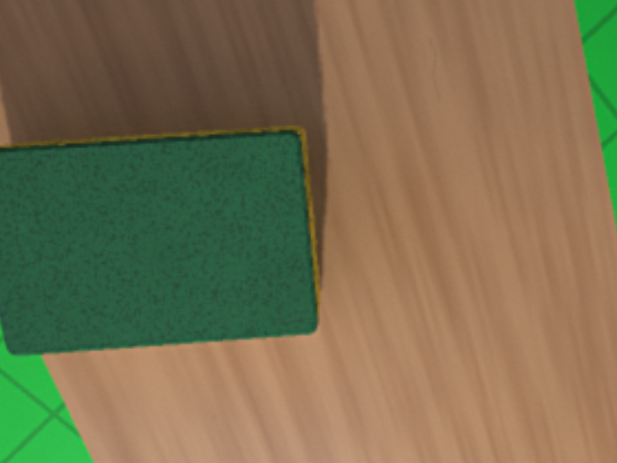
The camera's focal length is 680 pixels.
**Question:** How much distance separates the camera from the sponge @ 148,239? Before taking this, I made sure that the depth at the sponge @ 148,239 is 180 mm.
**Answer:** 180 mm

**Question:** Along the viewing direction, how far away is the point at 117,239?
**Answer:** Around 180 mm

